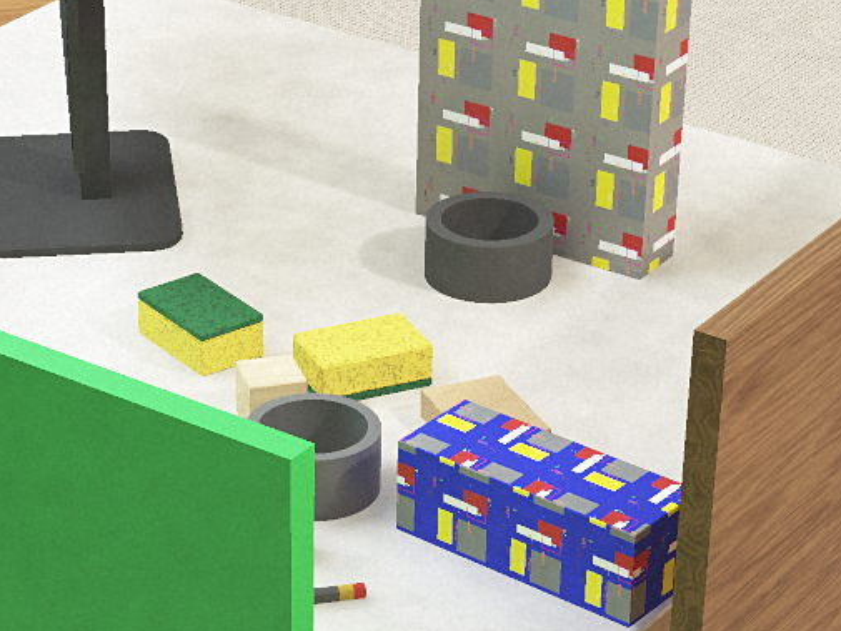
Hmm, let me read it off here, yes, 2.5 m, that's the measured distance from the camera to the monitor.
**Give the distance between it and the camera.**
2.5 m

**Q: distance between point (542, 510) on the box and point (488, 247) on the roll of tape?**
0.41 m

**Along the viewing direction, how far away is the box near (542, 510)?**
1.92 m

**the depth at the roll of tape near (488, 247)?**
2.28 m

